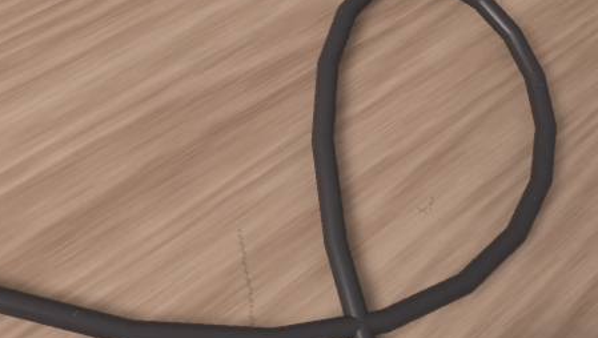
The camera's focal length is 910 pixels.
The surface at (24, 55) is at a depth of 16 cm.
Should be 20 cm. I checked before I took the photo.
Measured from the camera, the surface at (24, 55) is 20 cm away.
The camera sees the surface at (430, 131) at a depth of 22 cm.
